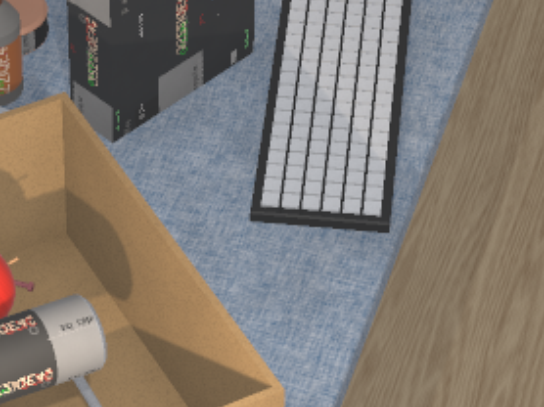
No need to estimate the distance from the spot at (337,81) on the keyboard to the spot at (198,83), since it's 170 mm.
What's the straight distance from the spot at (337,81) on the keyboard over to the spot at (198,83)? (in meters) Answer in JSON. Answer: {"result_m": 0.17}
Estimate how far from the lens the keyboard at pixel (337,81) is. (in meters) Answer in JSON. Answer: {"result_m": 3.37}
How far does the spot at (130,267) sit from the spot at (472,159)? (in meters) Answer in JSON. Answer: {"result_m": 1.57}
